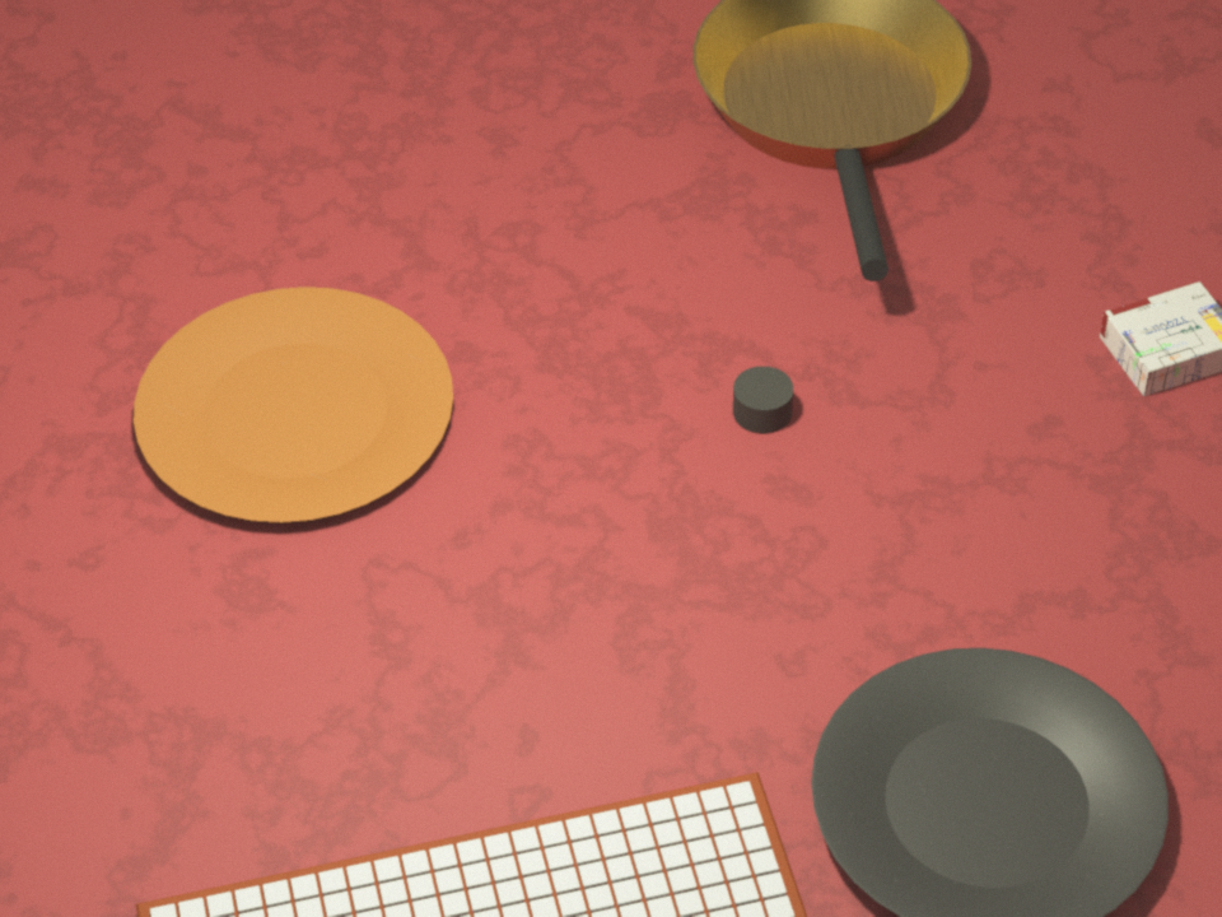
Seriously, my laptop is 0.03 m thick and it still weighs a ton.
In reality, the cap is 0.05 m wide.
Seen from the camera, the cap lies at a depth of 2.09 m.
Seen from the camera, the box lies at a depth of 2.13 m.
